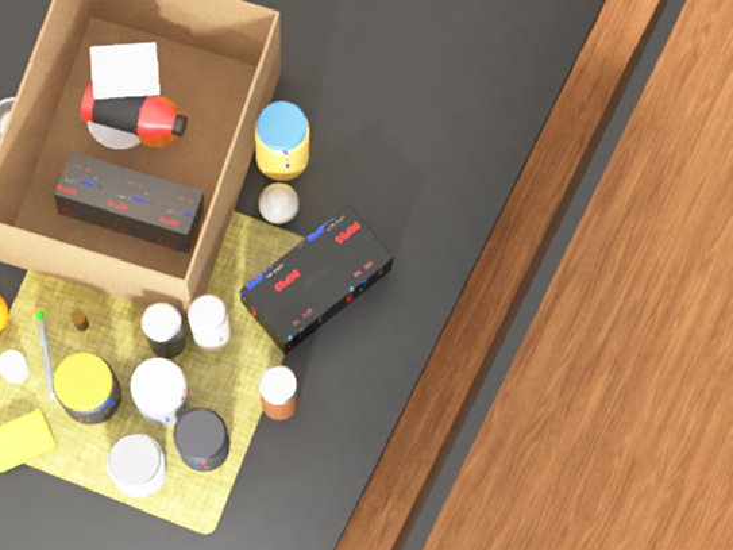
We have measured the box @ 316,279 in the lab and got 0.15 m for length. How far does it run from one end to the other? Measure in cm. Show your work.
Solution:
Actual span ≈ 15.0 cm (as stated)
Answer: 15.0 cm
